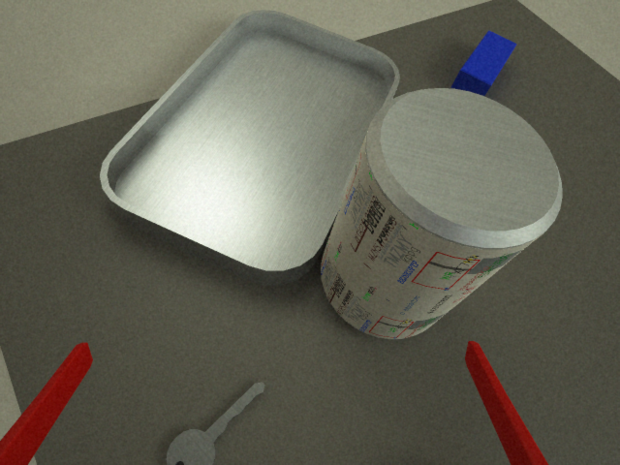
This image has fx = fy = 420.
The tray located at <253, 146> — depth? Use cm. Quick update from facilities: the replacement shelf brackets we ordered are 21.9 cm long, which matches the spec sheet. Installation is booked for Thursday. 27.8
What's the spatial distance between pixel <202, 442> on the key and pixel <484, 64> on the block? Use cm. 32.6
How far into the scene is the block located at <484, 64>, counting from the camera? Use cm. 33.3
